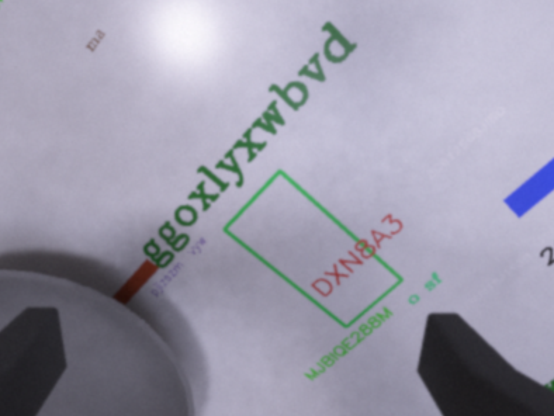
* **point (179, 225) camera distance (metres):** 0.19
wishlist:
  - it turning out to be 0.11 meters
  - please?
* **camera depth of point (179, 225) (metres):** 0.19
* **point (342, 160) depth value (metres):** 0.19
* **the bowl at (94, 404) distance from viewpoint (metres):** 0.22
